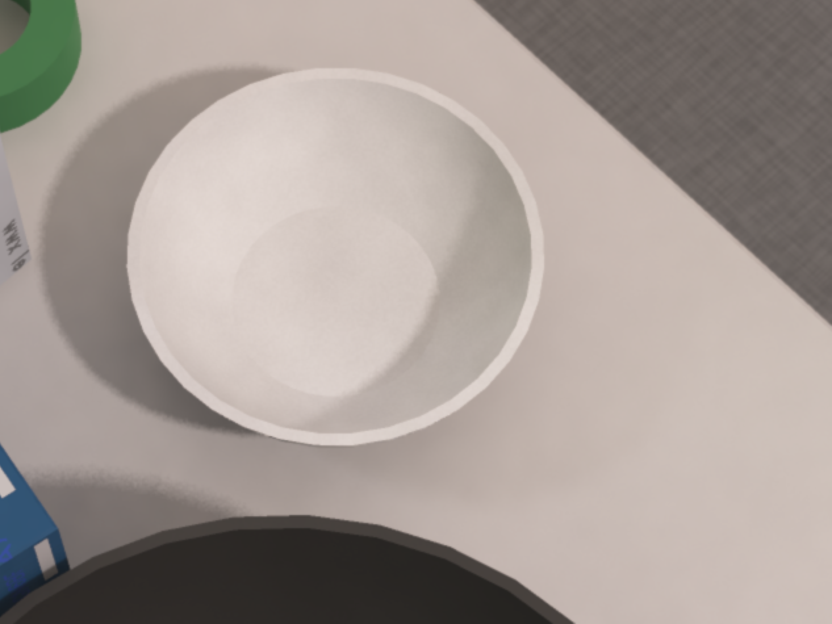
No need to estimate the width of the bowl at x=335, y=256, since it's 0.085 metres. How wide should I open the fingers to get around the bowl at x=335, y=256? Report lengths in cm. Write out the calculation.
Real size ≈ 8.5 cm (given)
So the width is 8.5 cm.
